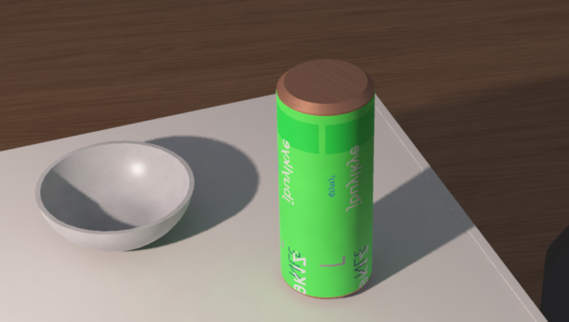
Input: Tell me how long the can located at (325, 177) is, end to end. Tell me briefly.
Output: Roughly 5.5 inches.
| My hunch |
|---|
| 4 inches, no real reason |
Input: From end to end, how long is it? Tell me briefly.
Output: It's 5.5 inches long.
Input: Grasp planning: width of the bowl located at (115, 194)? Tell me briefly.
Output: Something like 3.7 inches.
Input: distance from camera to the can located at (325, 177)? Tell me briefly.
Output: It's roughly 32.6 inches from the lens.
